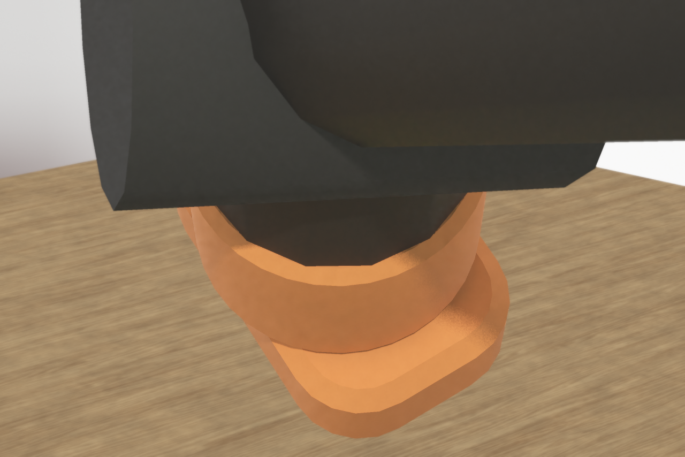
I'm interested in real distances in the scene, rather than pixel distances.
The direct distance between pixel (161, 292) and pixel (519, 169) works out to 3.84 metres.
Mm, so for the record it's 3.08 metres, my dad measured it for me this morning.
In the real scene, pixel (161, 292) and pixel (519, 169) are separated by 3.08 metres, point to point.
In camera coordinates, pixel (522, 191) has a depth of 4.05 metres.
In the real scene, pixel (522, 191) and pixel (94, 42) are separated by 3.74 metres, point to point.
